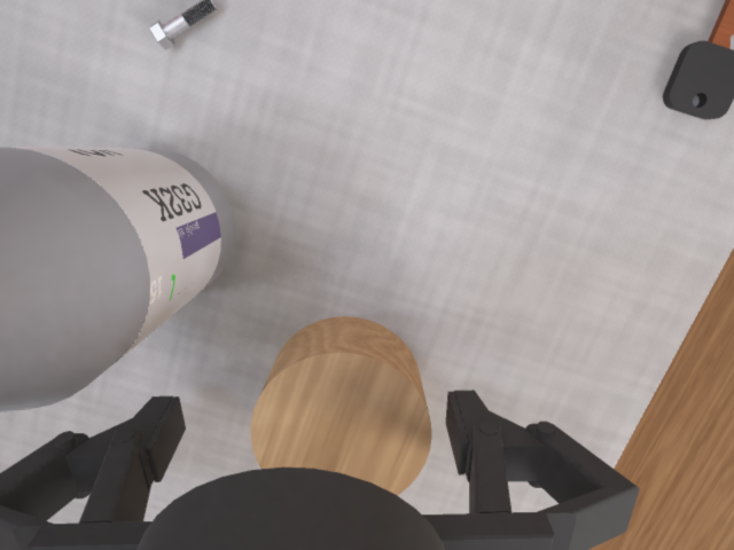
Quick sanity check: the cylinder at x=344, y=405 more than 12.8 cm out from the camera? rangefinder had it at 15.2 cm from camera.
Yes.
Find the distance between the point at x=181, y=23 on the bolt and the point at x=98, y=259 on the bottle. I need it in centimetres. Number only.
9.8
